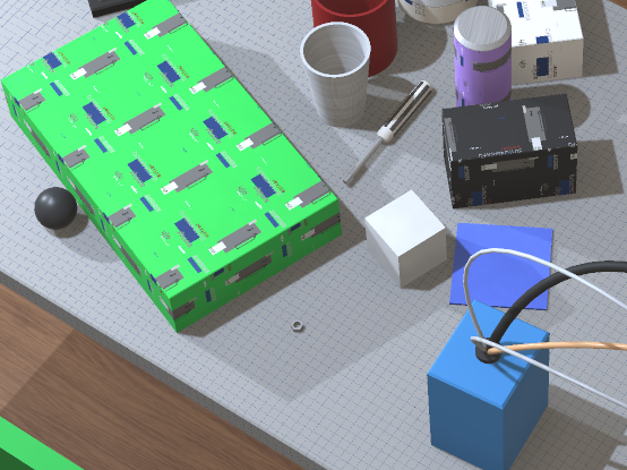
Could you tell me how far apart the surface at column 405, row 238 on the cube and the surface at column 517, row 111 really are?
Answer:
0.16 meters
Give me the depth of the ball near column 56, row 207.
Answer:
2.19 meters
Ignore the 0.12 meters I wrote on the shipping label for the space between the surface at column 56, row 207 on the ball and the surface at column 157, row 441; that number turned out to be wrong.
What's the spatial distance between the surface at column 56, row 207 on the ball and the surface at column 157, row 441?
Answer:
0.86 meters
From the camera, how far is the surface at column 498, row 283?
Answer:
2.15 meters
